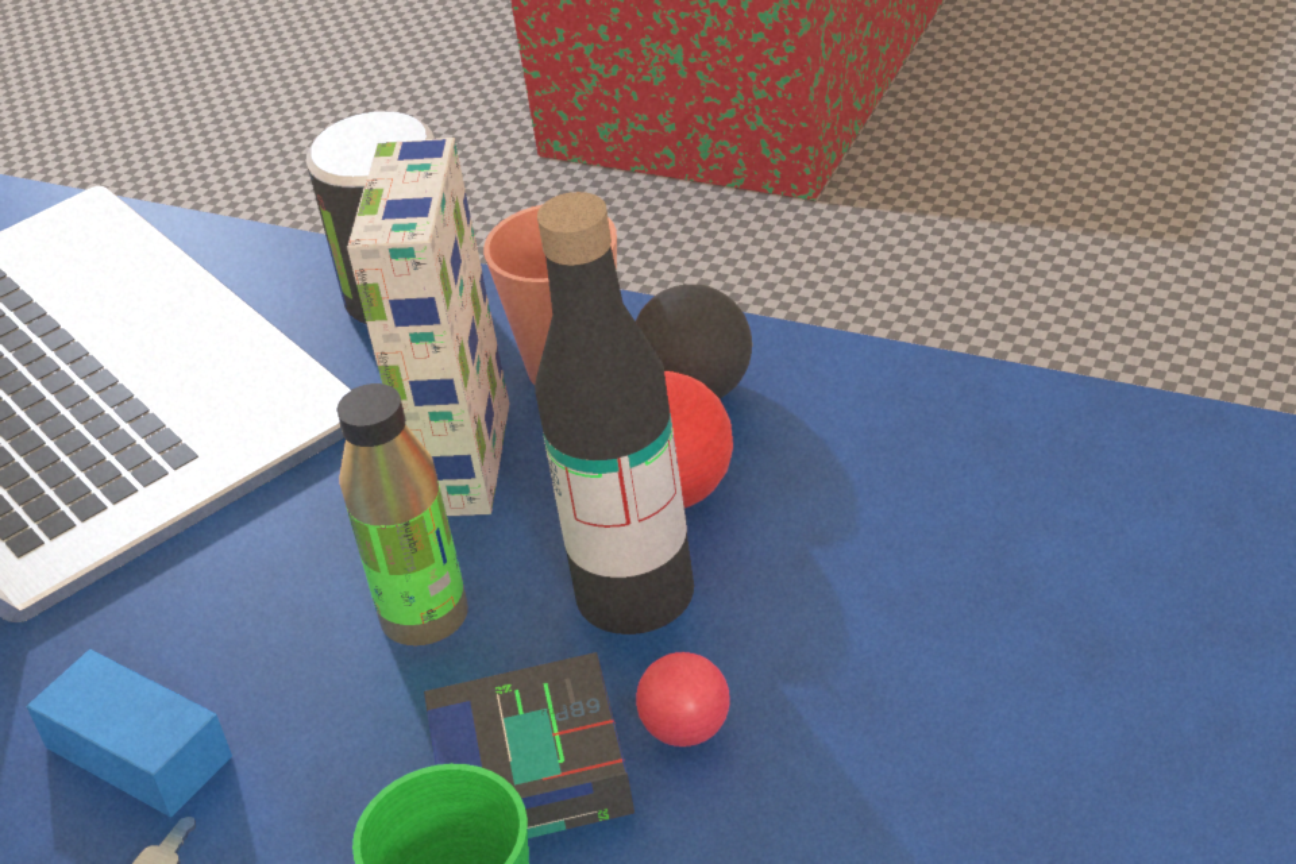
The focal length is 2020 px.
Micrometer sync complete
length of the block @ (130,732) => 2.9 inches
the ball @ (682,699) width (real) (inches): 1.3
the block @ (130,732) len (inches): 2.9
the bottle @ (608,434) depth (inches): 28.7
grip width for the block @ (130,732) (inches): 1.6
